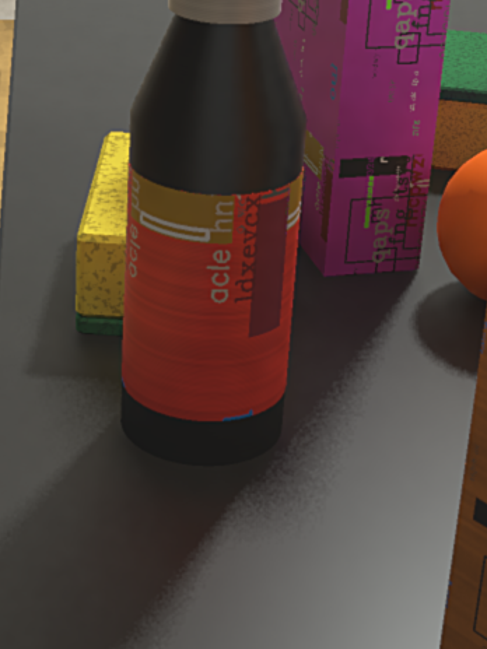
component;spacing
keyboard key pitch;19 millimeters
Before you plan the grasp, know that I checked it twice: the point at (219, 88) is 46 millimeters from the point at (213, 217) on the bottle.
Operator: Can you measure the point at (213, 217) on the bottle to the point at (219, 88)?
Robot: 46 millimeters
